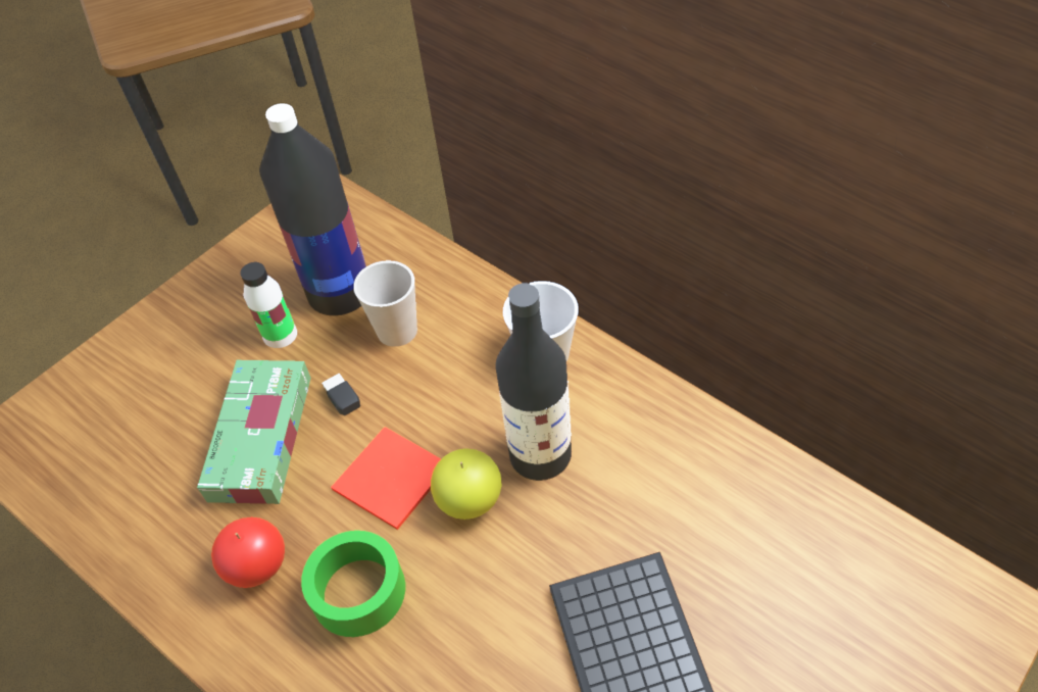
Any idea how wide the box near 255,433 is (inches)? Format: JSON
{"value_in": 3.8}
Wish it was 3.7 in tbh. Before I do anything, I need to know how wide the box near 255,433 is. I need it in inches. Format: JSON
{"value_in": 3.8}
